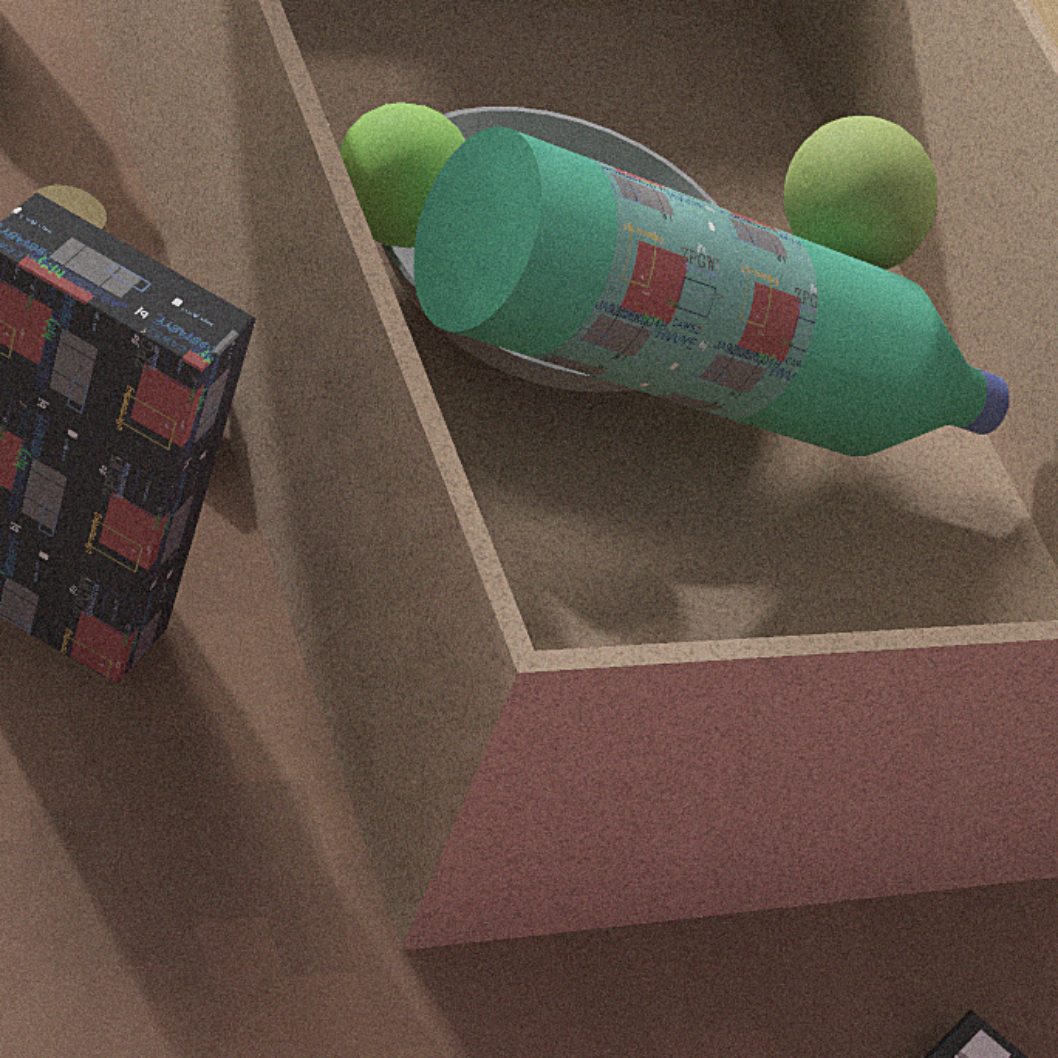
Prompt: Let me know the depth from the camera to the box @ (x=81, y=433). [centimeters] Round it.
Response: 110 cm

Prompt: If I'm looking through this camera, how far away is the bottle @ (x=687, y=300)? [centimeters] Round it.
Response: 124 cm

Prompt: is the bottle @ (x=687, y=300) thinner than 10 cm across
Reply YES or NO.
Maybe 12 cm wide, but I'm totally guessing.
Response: YES

